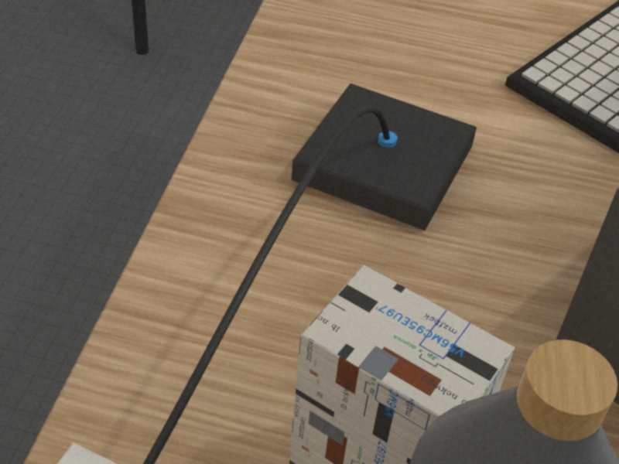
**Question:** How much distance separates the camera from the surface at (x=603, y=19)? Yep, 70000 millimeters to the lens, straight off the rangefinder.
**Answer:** It looks closer to 990 millimeters, so I'd double-check that 70000 millimeters.

